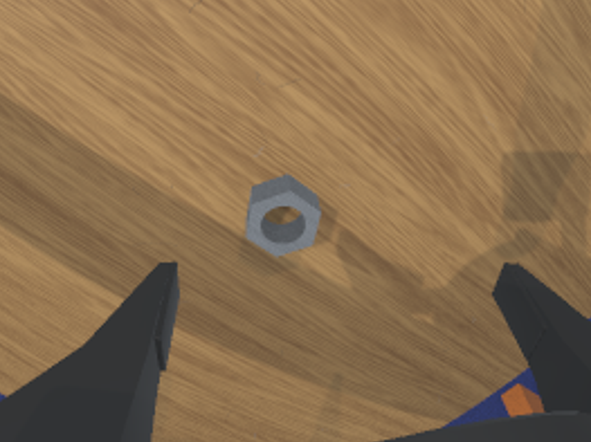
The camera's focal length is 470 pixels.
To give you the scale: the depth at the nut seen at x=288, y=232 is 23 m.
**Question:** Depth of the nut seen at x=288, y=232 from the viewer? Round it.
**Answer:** Roughly 23cm. The 23 m figure must have the wrong number or unit.

